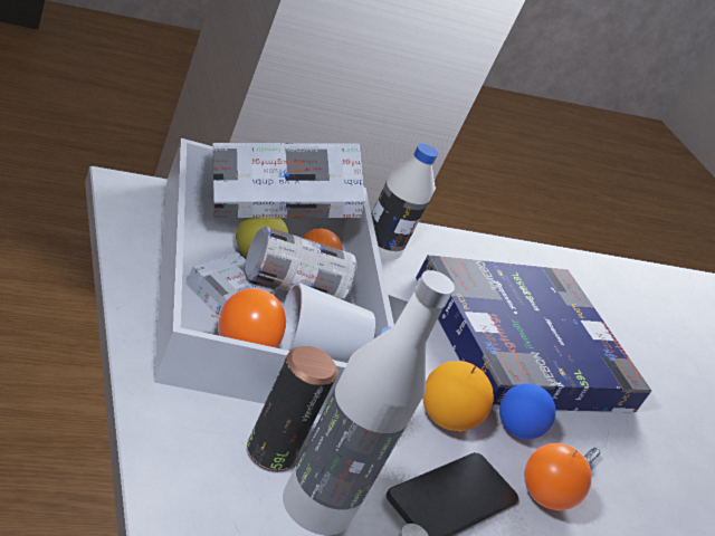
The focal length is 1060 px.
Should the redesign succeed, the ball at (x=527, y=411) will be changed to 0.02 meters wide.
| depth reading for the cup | 1.18 meters |
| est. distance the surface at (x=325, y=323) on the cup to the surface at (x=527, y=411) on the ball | 0.26 meters |
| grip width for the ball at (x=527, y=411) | 0.06 meters |
